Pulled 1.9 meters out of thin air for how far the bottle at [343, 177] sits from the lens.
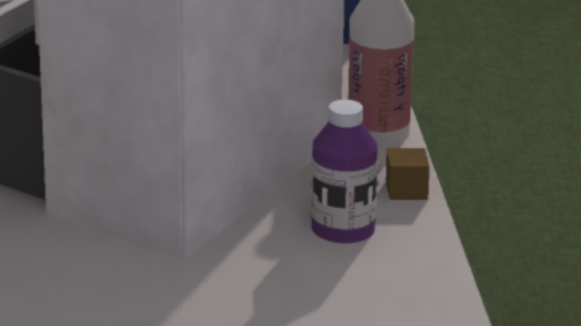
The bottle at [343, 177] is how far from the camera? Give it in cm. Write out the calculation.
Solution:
True size ~ 13.3 cm
Endpoints: (342, 242), (346, 100)
Apparent size = sqrt((346 - 342)**2 + (242 - 100)**2) = 142 px
Focal length ~ 1910 px
Distance from the camera = focal length * true size / apparent size = 1910 * 13.3 / 142 = 178.9 cm
